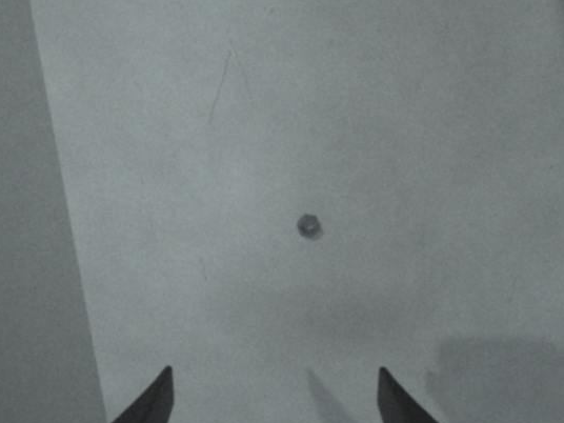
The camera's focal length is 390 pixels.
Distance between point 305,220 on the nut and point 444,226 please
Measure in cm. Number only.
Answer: 8.9
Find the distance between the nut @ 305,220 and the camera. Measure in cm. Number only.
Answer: 24.6
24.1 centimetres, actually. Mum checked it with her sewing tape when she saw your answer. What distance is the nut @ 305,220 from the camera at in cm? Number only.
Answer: 24.1
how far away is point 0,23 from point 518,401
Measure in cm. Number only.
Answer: 107.4
